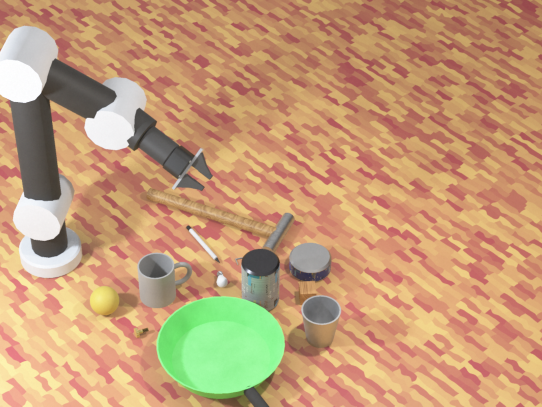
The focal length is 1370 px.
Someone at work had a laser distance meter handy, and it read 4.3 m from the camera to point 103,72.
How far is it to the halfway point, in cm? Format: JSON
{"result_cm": 215}
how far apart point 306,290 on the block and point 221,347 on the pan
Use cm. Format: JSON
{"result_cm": 27}
